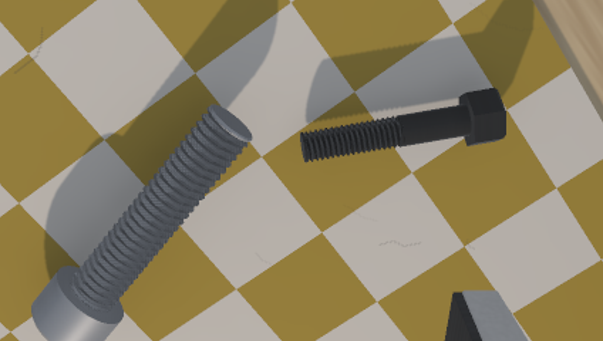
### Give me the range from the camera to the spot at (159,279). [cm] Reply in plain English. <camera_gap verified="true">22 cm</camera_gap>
Along the camera's viewing axis, the spot at (159,279) is 22 centimeters out.

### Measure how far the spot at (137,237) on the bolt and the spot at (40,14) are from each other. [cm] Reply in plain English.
The distance from the spot at (137,237) on the bolt to the spot at (40,14) is 4.9 centimeters.

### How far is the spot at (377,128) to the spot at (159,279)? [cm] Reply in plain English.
In the real scene, the spot at (377,128) and the spot at (159,279) are separated by 6 centimeters, point to point.

